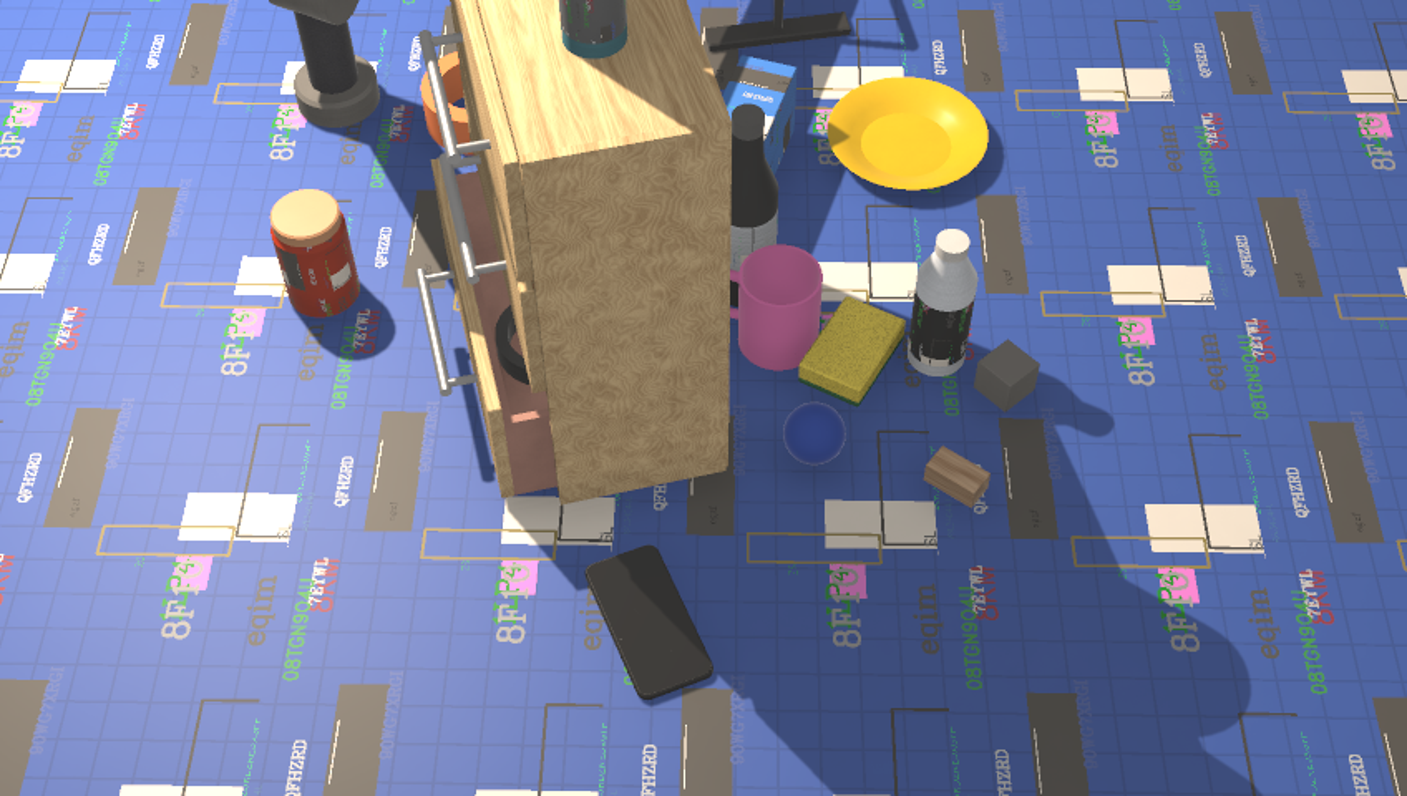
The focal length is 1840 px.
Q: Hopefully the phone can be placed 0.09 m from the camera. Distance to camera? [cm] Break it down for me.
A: Physical span ≈ 6.8 cm
Edges: (613, 637), (684, 605)
Span in the image = √((684 − 613)² + (637 − 605)²) = 78 px
Depth = focal length × physical span ÷ span in the image = 1840 × 6.8 ÷ 78 = 160.4 cm
